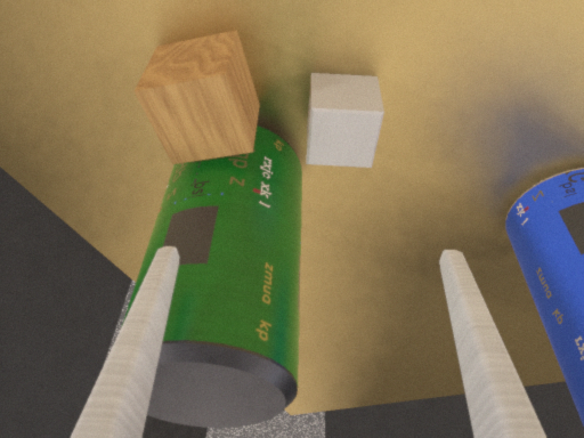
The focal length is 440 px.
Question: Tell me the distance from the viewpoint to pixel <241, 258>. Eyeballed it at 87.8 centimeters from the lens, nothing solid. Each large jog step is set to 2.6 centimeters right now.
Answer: 15.7 centimeters

